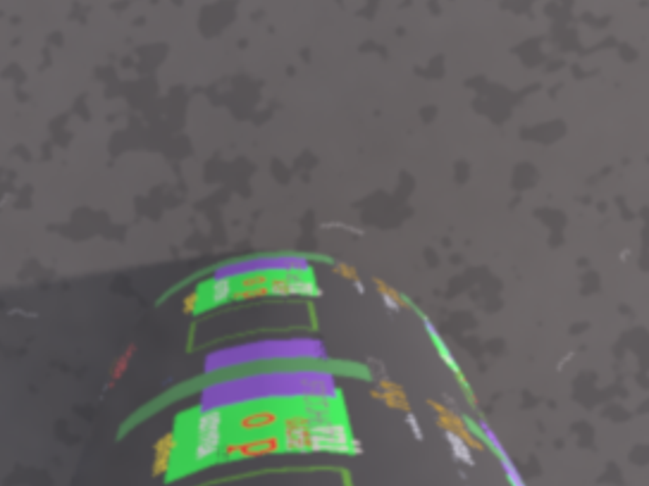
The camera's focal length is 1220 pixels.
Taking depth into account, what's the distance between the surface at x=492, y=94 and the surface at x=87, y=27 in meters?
0.07
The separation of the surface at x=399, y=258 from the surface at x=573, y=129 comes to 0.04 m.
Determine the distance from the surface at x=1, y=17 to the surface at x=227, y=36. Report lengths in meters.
0.04
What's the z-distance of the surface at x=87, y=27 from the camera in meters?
0.22
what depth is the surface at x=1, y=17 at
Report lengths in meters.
0.22
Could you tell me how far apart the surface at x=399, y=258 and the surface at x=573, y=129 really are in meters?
0.04
